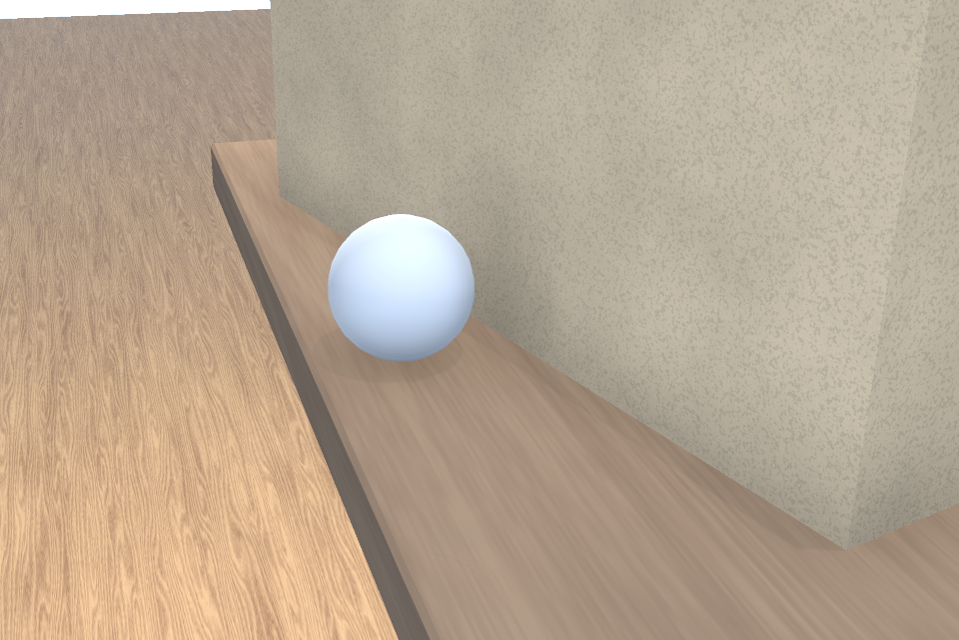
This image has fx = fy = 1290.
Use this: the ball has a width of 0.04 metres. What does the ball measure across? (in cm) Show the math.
Real size ≈ 4.0 cm, as given
Answer: 4.0 cm
